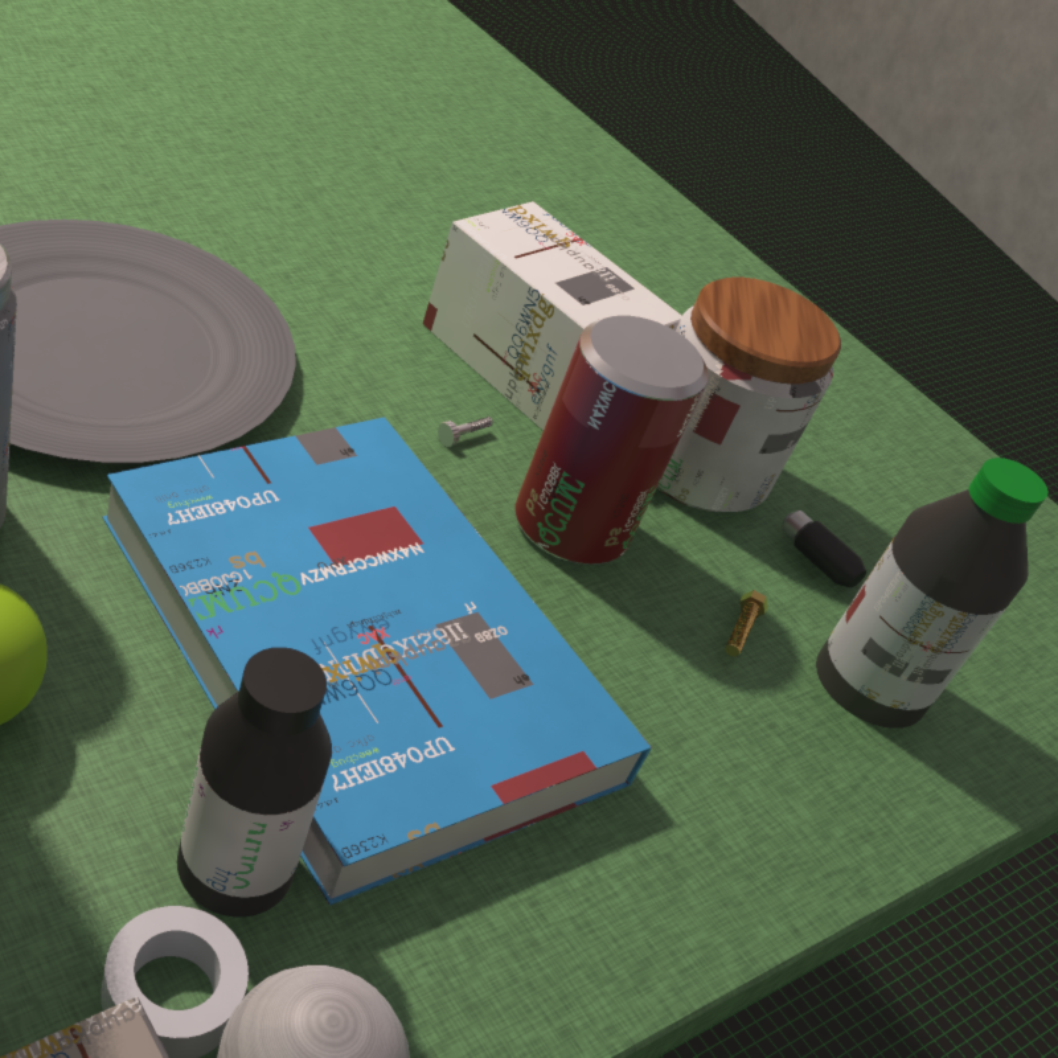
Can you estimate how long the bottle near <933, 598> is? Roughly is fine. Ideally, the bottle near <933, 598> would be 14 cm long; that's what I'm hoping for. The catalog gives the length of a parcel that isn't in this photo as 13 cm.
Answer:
About 15 cm
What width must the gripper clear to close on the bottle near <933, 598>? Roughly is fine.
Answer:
About 6 cm
